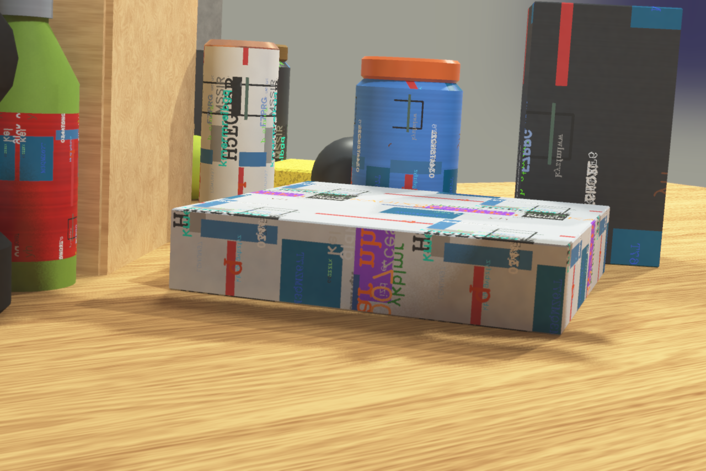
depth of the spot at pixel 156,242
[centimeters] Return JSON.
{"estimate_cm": 71}
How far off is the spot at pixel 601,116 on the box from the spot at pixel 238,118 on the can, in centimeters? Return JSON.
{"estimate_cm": 24}
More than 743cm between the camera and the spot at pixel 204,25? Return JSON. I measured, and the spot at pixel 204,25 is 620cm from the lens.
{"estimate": false}
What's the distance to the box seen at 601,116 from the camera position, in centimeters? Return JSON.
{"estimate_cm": 73}
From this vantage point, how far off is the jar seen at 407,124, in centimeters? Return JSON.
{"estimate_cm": 75}
